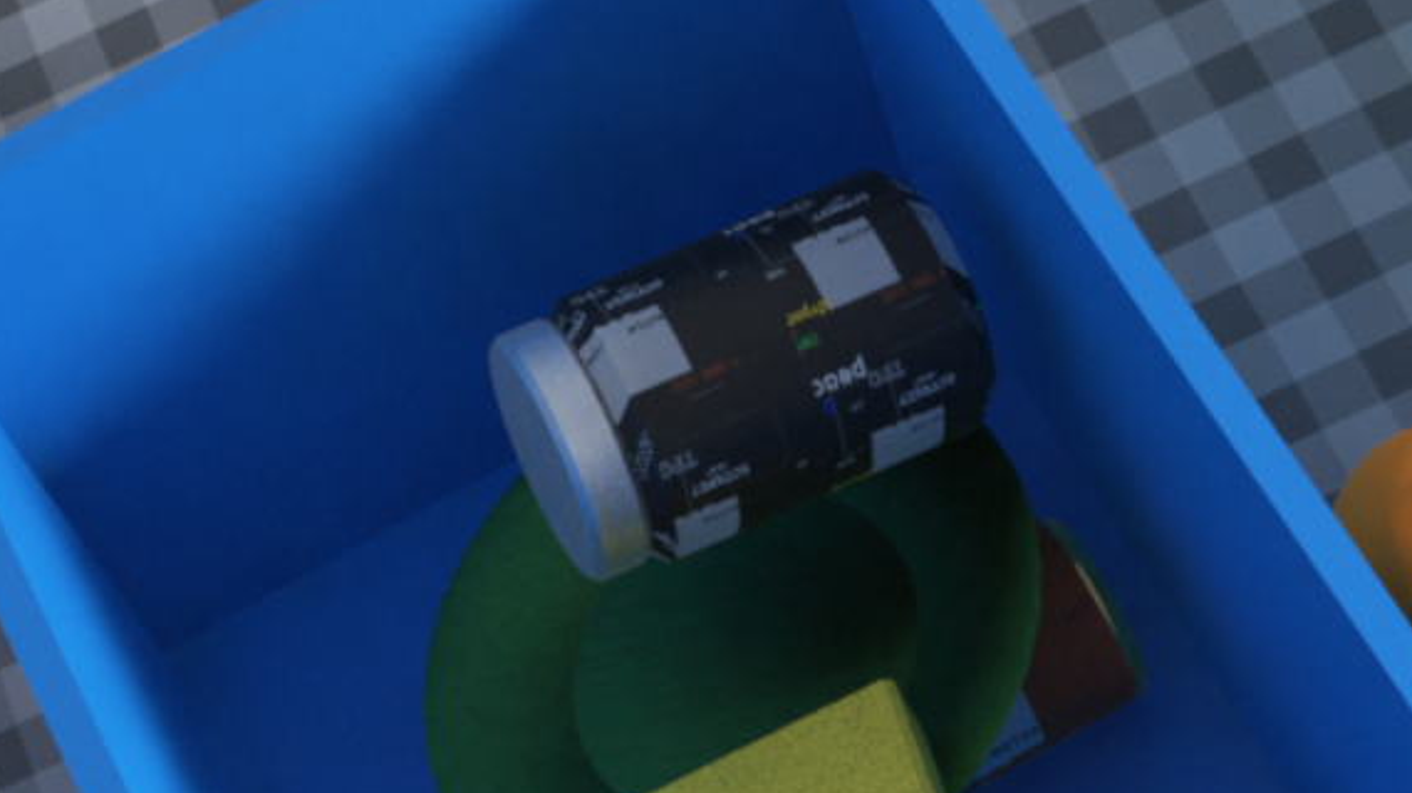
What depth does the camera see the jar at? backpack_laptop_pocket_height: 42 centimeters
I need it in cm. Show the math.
Physical size: about 11.8 cm
Endpoints: (523, 469), (967, 279)
Size in pixels = sqrt((967 - 523)^2 + (469 - 279)^2) = 483 px
Focal length: about 4450 px
Distance = focal length * physical size / size in pixels = 4450 * 11.8 / 483 = 108.7 cm
